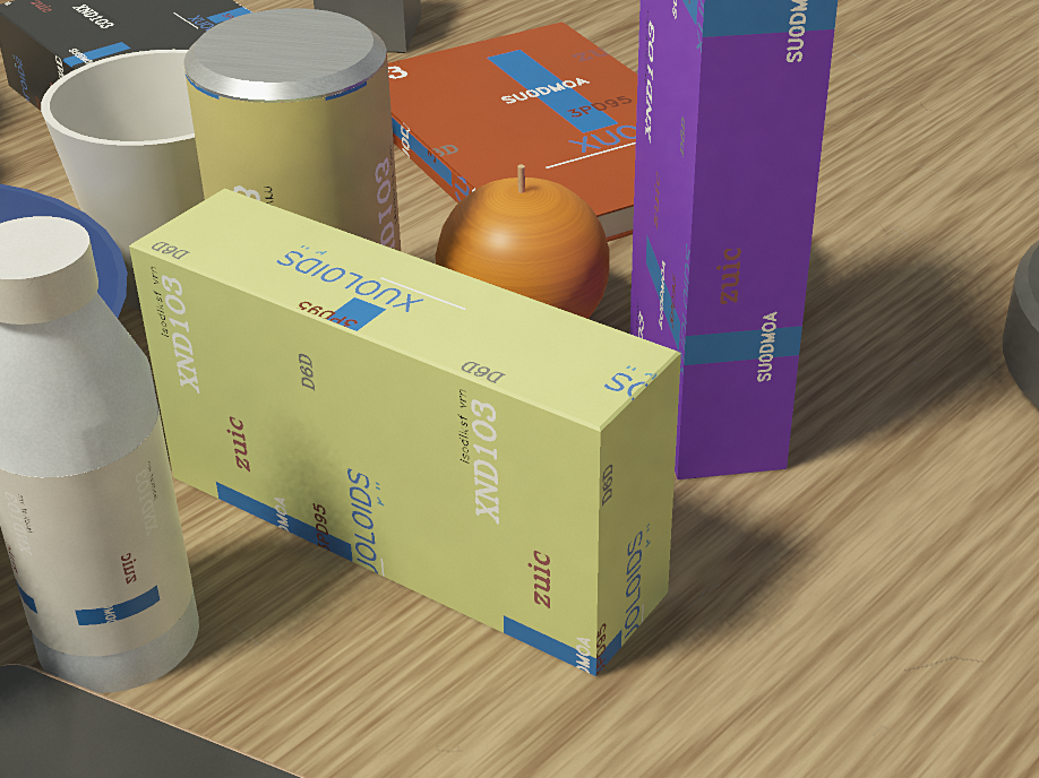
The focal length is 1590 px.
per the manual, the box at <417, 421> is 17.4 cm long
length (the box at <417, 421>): 17.4 cm
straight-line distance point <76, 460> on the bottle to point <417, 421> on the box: 9.2 cm
